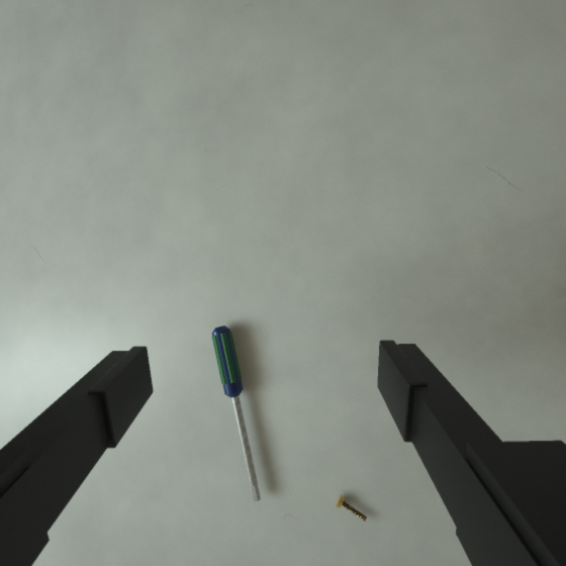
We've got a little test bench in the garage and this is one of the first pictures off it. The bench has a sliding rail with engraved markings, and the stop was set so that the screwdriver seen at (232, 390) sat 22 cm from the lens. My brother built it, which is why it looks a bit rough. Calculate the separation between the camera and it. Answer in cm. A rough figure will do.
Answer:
22 cm
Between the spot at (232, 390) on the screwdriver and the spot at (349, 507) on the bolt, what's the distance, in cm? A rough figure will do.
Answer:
Approximately 10 cm
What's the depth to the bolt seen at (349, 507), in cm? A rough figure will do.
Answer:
Approximately 20 cm
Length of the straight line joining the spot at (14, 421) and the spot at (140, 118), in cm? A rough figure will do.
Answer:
Approximately 29 cm
